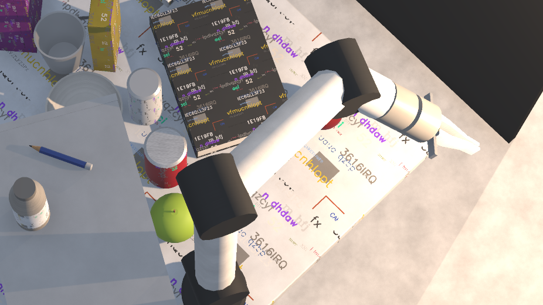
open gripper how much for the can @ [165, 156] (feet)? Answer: 0.2
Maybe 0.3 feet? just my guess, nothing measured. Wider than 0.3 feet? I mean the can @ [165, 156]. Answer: no
